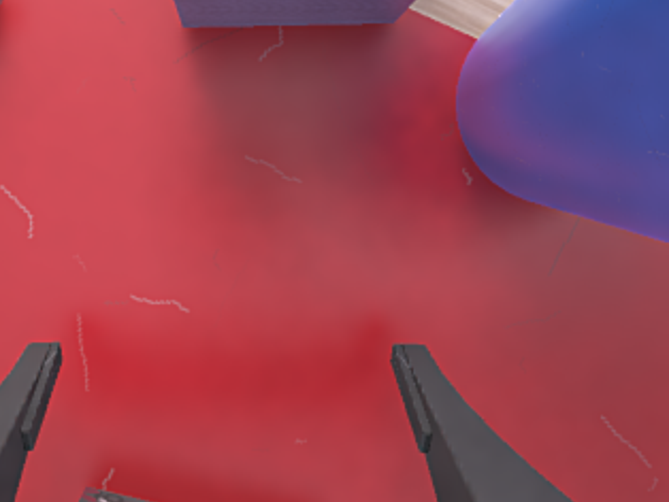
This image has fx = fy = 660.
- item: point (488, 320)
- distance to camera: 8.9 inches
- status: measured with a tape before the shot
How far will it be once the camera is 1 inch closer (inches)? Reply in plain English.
That comes to 7.9 inches.

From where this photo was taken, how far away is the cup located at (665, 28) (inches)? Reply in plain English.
The cup located at (665, 28) is at a depth of 3.7 inches.

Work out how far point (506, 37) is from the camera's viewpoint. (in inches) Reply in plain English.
The z-distance from the camera to point (506, 37) is 6.6 inches.

